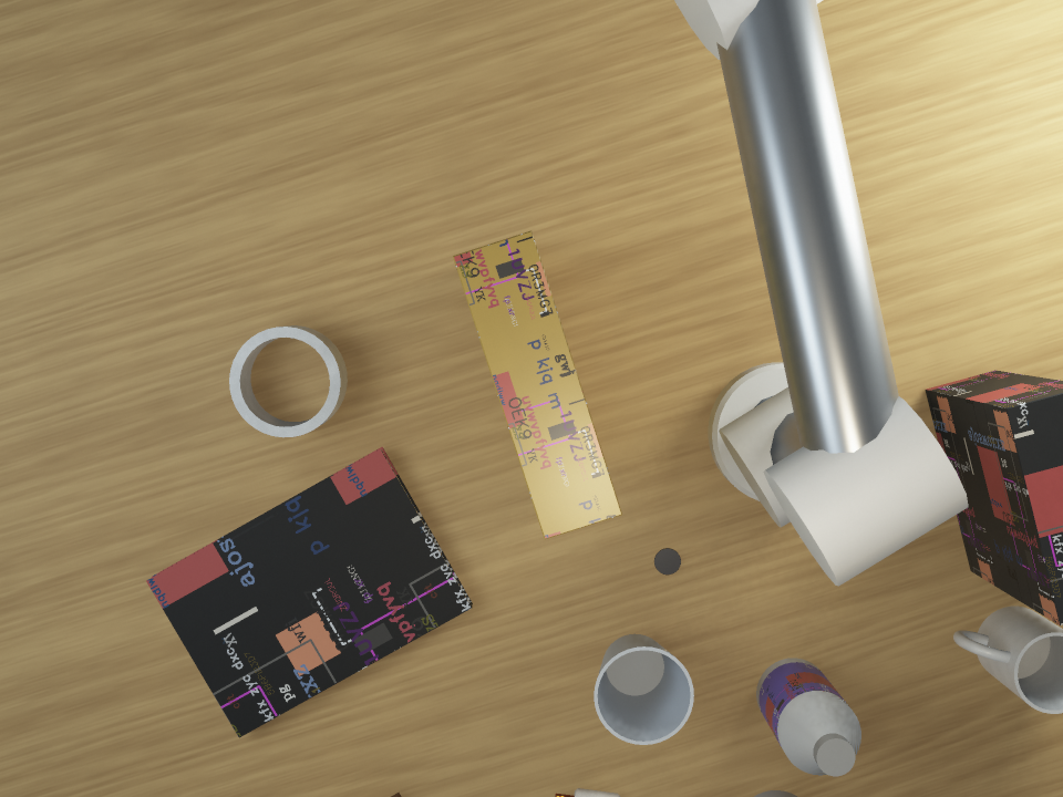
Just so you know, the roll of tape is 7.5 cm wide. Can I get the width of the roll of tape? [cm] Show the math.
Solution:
Actual span = 7.5 cm (from the question)
No estimate is needed, so the answer is 7.5 cm.
